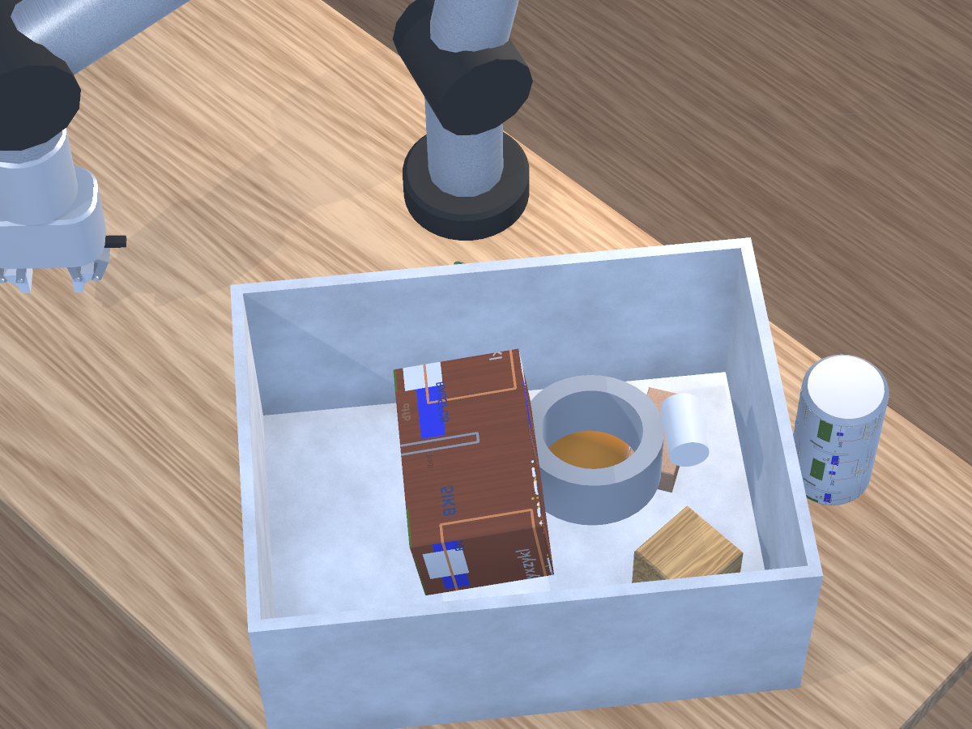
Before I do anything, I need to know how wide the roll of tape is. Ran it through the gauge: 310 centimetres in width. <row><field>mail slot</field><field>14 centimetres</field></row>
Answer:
Roughly 9 centimetres. The 310 centimetres figure must have the wrong number or unit.
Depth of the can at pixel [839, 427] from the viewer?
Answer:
around 176 centimetres
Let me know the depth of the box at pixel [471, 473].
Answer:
around 165 centimetres
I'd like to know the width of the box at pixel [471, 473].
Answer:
around 10 centimetres
